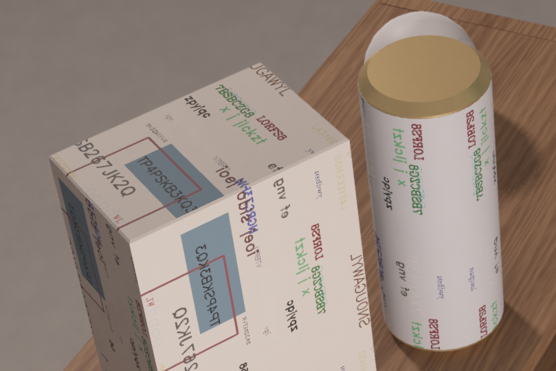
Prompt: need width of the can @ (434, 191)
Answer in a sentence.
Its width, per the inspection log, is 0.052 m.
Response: No need to estimate: it's 0.052 m.

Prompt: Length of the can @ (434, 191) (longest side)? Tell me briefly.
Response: 0.14 m end to end.

